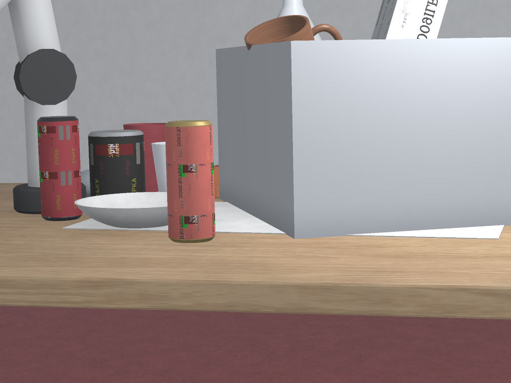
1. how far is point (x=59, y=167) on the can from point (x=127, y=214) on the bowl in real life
0.16 metres
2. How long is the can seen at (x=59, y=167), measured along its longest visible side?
0.13 metres
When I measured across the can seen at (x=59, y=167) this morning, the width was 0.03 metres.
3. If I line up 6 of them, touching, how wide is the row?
0.18 metres
